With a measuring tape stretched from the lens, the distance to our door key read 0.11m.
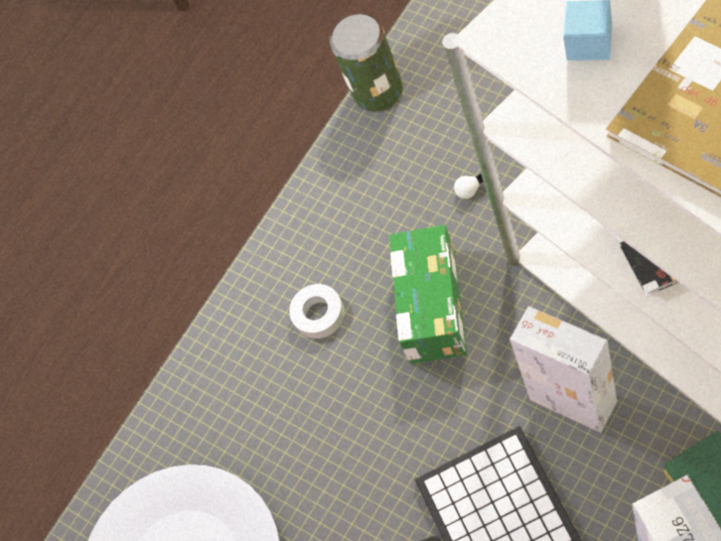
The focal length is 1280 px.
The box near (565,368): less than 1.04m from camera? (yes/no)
No.
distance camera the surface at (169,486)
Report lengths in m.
1.45m.
